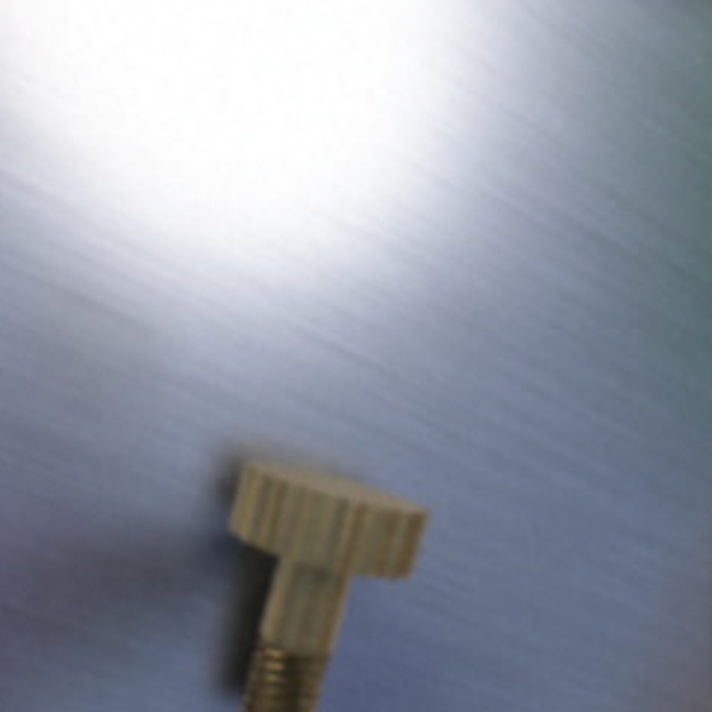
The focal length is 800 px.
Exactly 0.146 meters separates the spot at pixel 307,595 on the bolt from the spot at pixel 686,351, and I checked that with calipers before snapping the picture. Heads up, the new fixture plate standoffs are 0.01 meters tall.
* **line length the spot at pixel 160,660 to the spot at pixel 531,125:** 0.18 meters
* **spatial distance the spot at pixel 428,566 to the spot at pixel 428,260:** 0.088 meters
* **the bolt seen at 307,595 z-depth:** 0.188 meters
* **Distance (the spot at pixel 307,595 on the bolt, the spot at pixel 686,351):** 0.146 meters
